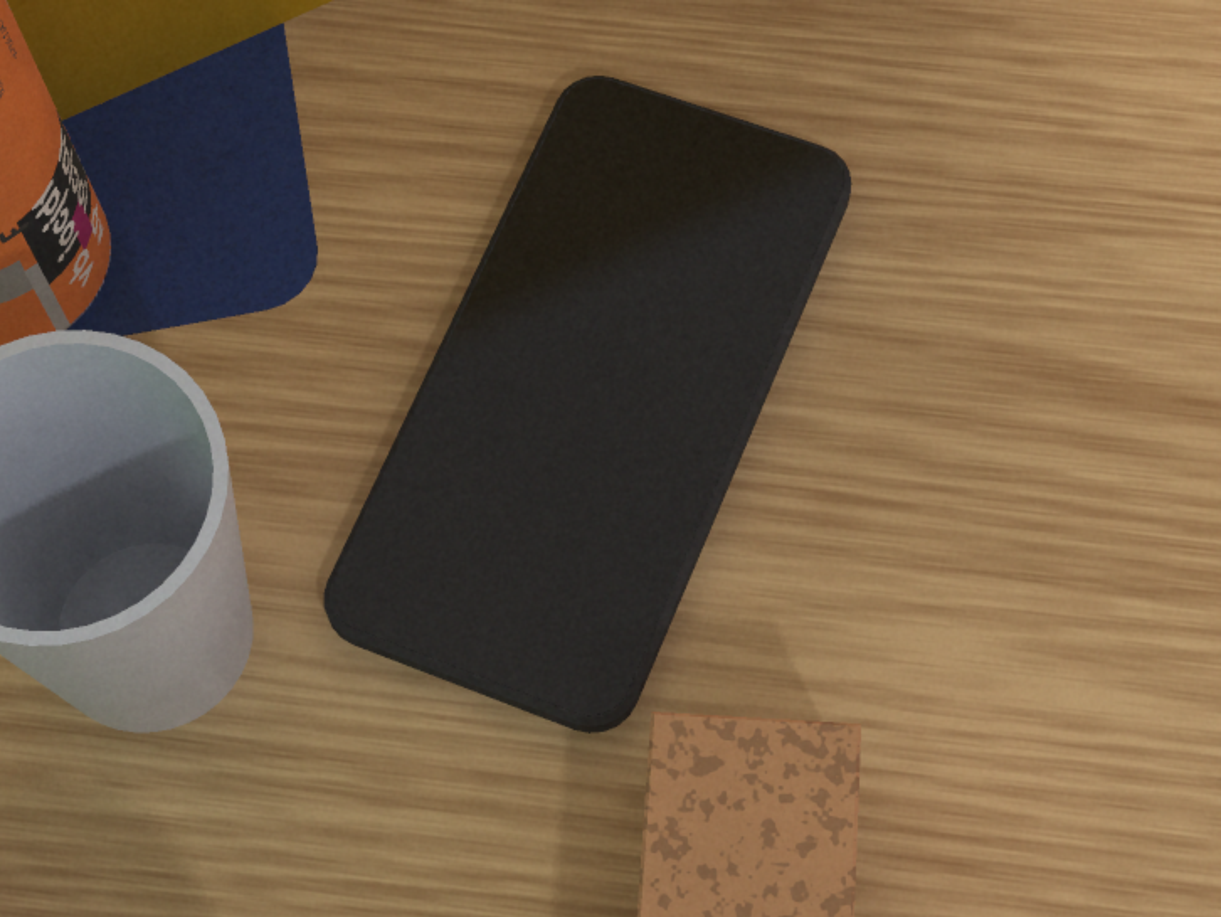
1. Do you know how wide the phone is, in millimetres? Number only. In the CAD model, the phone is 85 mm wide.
85
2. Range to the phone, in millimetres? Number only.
658
